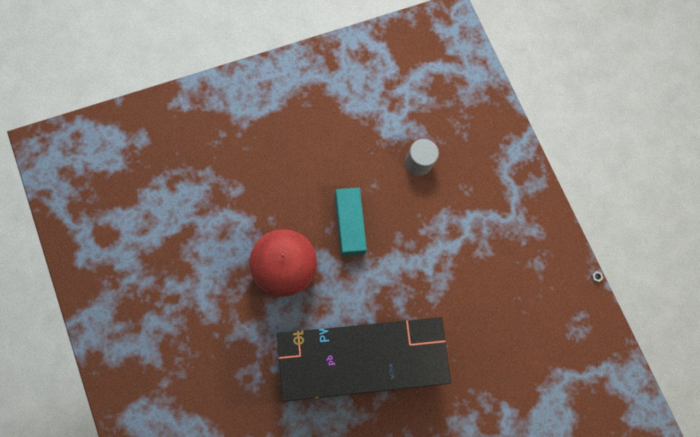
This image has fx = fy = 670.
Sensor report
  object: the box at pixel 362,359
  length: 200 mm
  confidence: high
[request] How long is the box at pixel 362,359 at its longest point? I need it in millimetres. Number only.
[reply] 200
